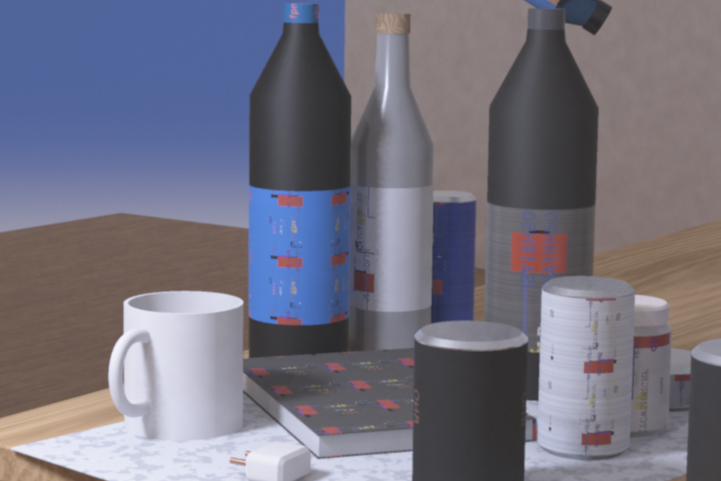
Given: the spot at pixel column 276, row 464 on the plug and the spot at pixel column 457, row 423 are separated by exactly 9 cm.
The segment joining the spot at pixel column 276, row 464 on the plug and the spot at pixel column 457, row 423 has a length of 9 cm.
